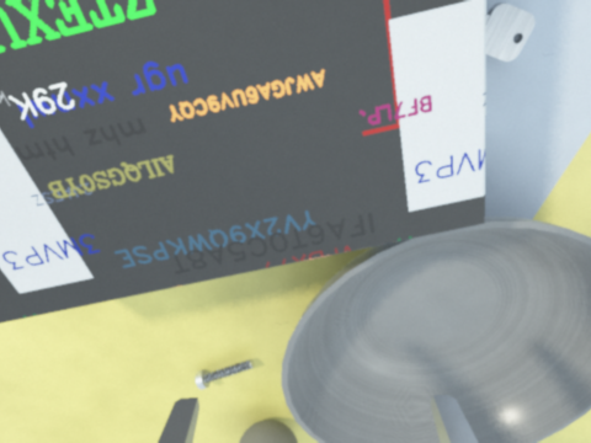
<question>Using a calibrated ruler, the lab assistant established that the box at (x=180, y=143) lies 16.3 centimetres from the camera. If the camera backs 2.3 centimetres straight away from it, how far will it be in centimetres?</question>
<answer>18.6</answer>
